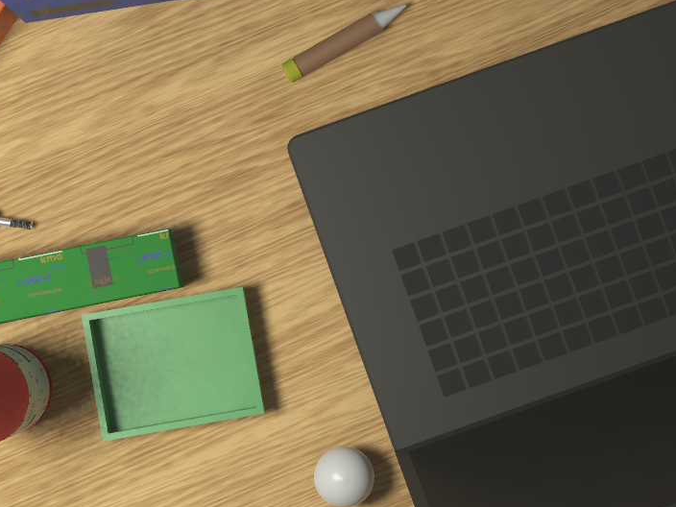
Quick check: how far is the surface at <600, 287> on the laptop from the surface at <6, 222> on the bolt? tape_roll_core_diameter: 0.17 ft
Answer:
1.4 ft
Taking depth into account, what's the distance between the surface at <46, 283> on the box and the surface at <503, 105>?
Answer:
1.1 ft
